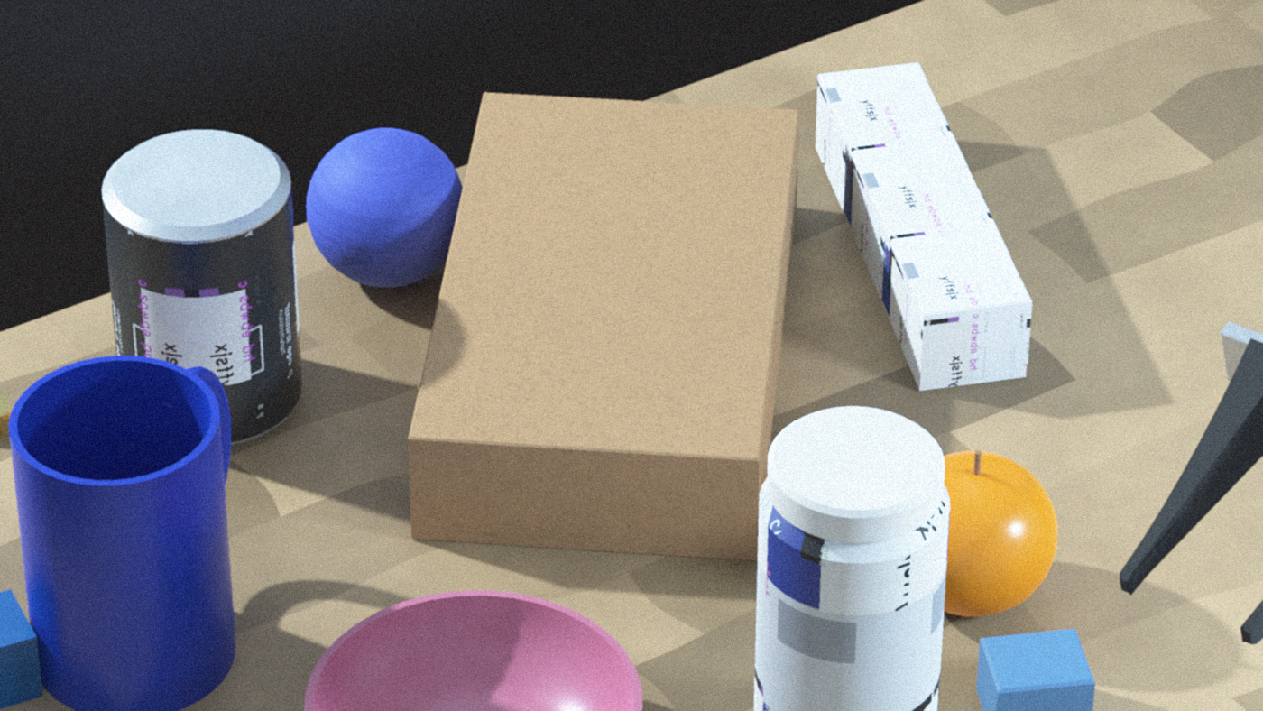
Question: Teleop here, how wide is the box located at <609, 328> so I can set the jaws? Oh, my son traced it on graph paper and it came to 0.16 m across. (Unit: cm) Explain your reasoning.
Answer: Physical size = 16.0 cm, as given
There's nothing to calculate: the width is 16.0 cm.
